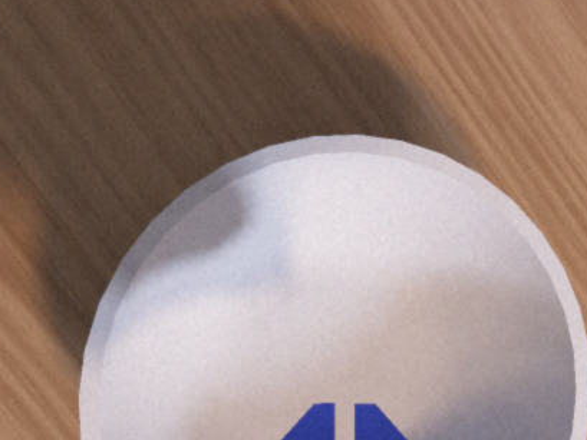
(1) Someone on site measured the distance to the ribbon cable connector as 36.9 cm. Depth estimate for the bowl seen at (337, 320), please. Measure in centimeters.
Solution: 16 cm
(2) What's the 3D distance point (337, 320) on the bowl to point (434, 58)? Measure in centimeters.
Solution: 5.9 cm
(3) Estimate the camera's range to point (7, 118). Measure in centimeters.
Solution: 15.6 cm
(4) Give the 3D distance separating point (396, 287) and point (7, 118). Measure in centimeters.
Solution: 8.3 cm
